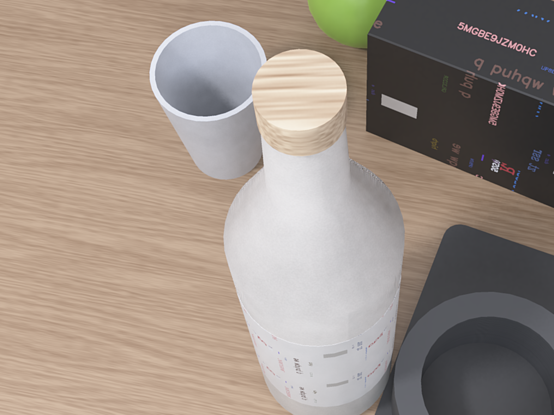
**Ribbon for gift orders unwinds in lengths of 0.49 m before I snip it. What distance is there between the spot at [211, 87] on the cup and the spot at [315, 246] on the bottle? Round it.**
0.28 m

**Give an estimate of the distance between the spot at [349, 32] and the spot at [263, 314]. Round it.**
0.27 m

